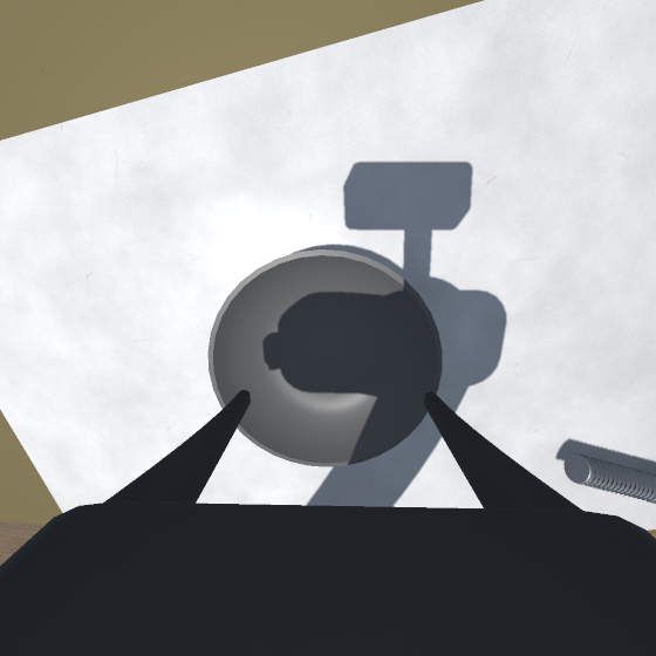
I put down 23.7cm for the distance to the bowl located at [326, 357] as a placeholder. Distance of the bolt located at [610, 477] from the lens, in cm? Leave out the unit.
18.5

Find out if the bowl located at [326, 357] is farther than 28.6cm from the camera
No.

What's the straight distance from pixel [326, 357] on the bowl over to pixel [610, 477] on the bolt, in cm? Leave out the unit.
20.4

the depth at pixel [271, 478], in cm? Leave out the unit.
22.5

